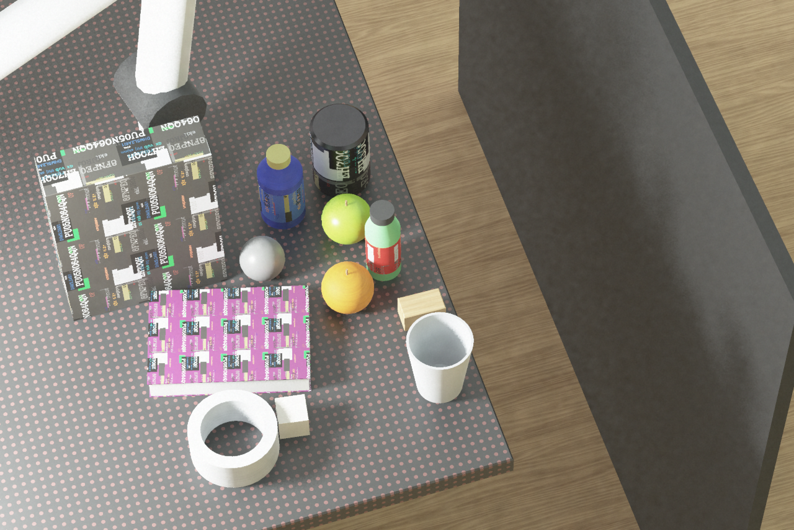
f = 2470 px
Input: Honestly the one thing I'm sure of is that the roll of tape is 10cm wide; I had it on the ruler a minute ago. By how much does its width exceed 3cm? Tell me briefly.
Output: That would be 7cm.
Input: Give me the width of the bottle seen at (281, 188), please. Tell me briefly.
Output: Width-wise, the bottle seen at (281, 188) comes in at 5cm.
